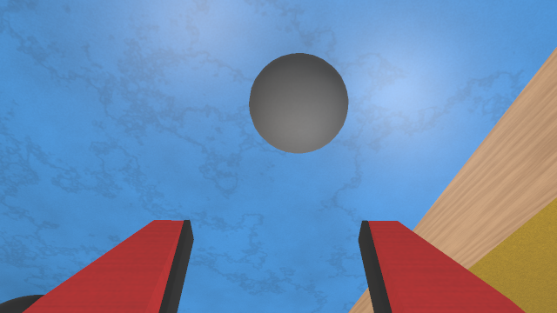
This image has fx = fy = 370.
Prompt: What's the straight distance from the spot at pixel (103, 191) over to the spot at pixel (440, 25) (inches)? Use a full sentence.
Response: The direct distance between the spot at pixel (103, 191) and the spot at pixel (440, 25) works out to 7.4 inches.

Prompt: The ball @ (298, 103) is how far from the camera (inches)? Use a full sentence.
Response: The distance from the camera to the ball @ (298, 103) is 5.1 inches.

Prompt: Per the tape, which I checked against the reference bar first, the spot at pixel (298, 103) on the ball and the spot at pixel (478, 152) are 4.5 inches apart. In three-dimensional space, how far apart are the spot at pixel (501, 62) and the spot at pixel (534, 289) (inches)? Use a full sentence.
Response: In the real scene, the spot at pixel (501, 62) and the spot at pixel (534, 289) are separated by 85 inches, point to point.

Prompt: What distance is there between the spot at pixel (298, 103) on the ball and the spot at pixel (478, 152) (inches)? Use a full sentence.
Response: The spot at pixel (298, 103) on the ball and the spot at pixel (478, 152) are 4.5 inches apart.

